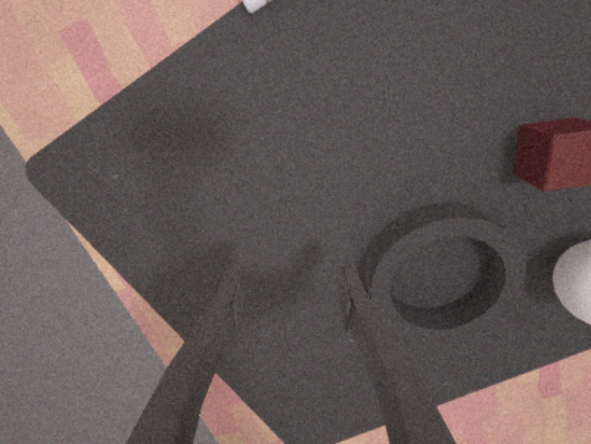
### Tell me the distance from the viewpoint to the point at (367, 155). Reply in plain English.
I'd say 0.223 m.

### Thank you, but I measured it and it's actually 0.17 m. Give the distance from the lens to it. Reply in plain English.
0.17 m from the camera.

